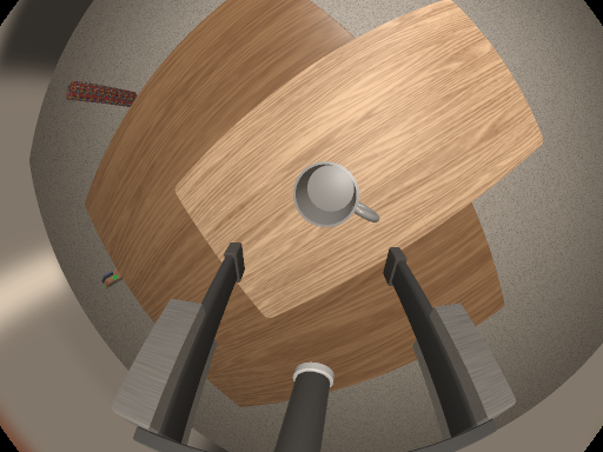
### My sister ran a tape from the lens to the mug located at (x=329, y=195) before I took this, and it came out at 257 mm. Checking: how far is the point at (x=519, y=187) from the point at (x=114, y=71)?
2649 mm

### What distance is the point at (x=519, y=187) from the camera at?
Depth: 719 mm.

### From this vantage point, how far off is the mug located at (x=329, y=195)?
The camera is 257 mm from the mug located at (x=329, y=195).

